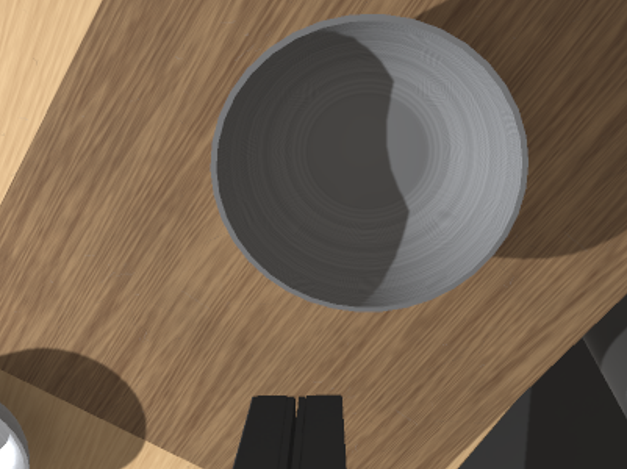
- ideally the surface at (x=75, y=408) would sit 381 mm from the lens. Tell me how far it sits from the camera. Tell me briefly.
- 450 mm.
